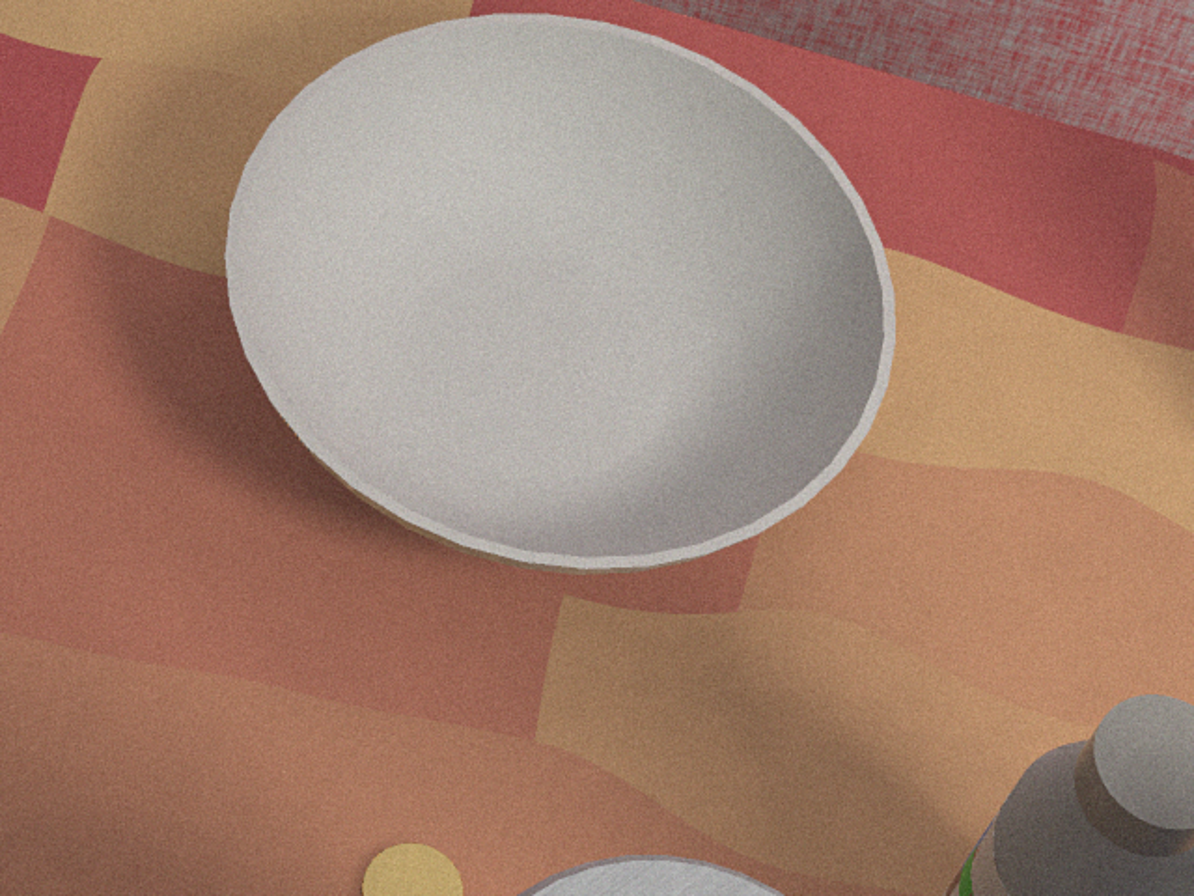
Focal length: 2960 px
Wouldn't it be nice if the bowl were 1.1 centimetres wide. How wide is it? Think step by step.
Distance from the camera ≈ 71.5 cm
Edge pixels: (230, 294), (892, 294)
Apparent size = 892 - 230 = 662 px
True size = distance from the camera × apparent size / focal length = 71.5 × 662 / 2960 = 16.0 cm
